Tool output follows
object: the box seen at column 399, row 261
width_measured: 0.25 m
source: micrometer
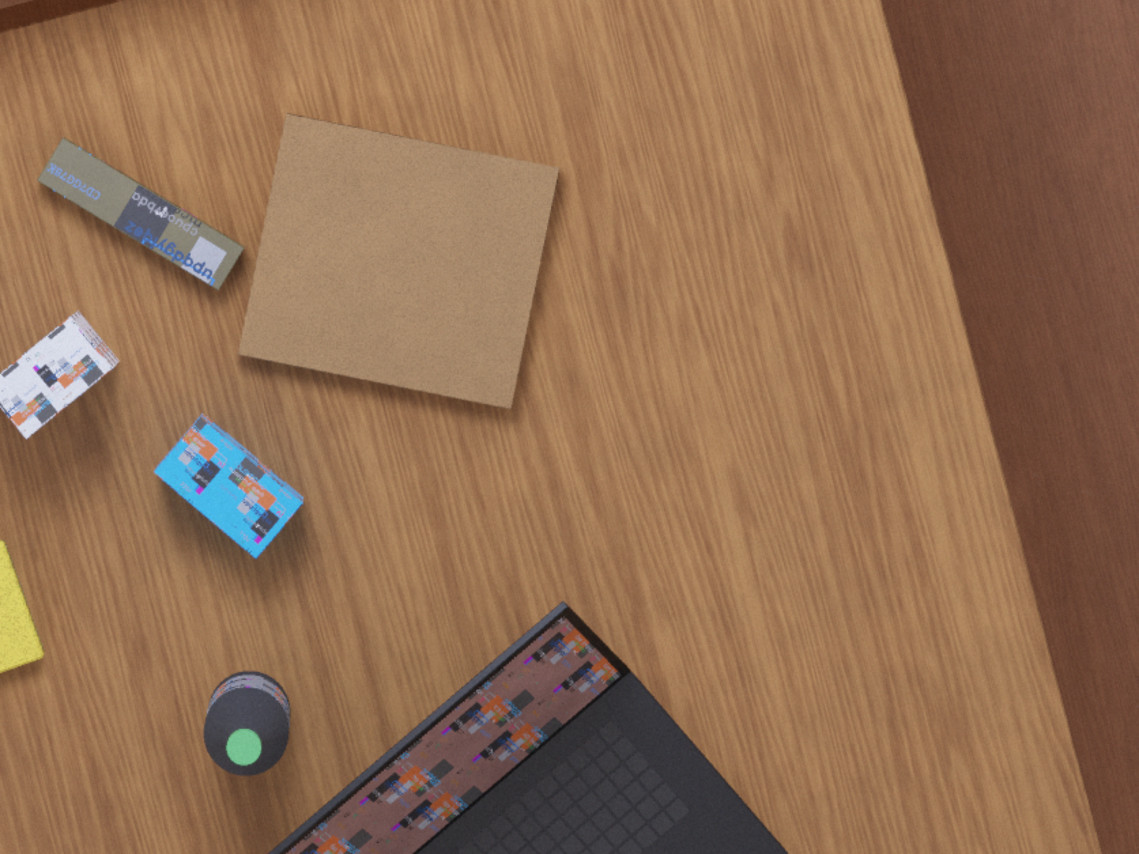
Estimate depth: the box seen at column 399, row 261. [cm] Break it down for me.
True size ≈ 25.0 cm (as stated)
Endpoints: (263, 234), (535, 288)
Apparent size = sqrt((535 - 263)^2 + (288 - 234)^2) = 277 px
Focal length ≈ 5770 px
Depth = focal length * true size / apparent size = 5770 * 25.0 / 277 = 520.8 cm
